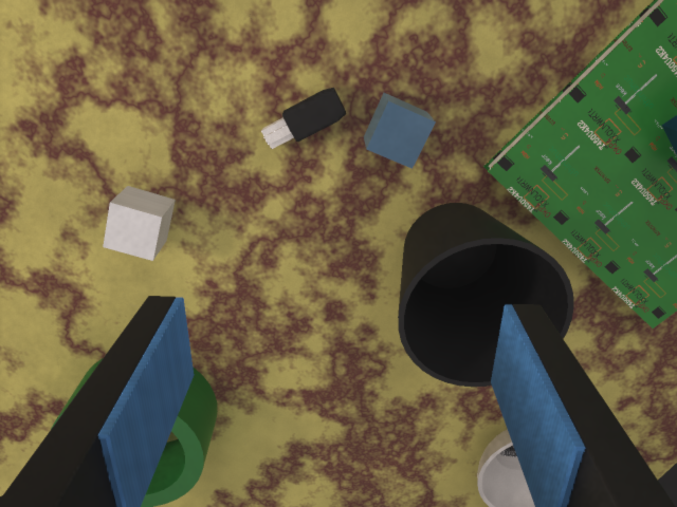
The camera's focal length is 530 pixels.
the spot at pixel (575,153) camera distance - 30.4 cm
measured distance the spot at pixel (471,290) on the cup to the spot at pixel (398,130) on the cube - 12.1 cm
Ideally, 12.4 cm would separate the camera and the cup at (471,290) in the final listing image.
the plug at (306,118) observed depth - 29.1 cm
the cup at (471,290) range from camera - 34.2 cm
